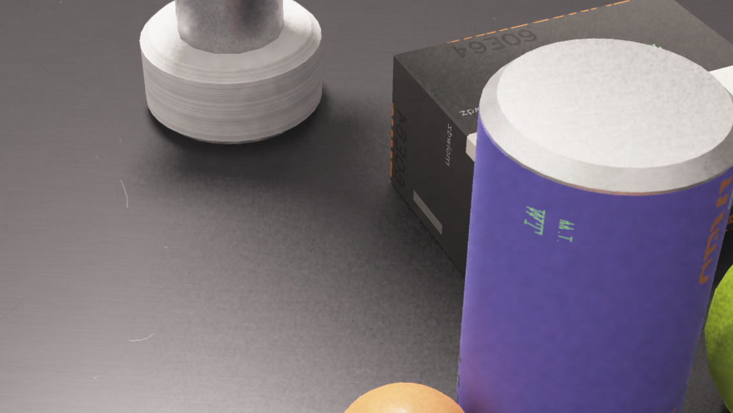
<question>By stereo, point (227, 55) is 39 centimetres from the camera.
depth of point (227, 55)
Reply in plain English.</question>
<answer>That's given as 39 centimetres.</answer>
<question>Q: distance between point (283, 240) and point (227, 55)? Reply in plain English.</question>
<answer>I get 6.5 centimetres.</answer>
